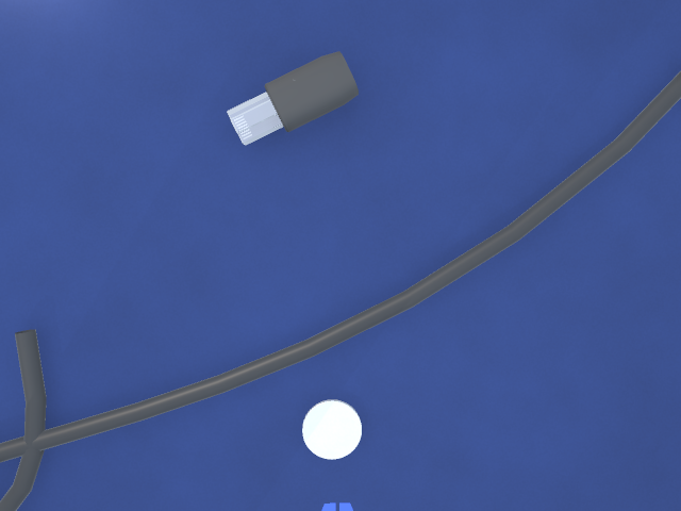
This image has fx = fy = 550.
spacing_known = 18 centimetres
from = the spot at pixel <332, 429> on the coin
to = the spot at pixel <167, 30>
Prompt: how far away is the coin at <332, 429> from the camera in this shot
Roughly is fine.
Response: 23 centimetres

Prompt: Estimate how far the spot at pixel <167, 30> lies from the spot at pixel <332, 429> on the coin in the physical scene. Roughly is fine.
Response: 18 centimetres

